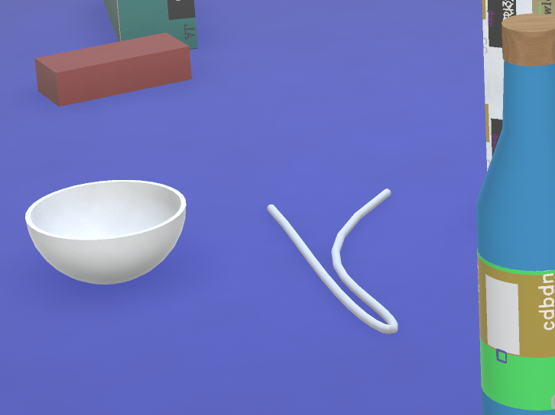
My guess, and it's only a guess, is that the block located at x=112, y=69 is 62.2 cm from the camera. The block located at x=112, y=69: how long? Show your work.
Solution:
Depth ~ 163.9 cm
Edge pixels: (37, 84), (189, 54)
Size in pixels = sqrt((189 - 37)**2 + (84 - 54)**2) = 155 px
Focal length ~ 2090 px
Physical size = depth * size in pixels / focal length = 163.9 * 155 / 2090 = 12.2 cm
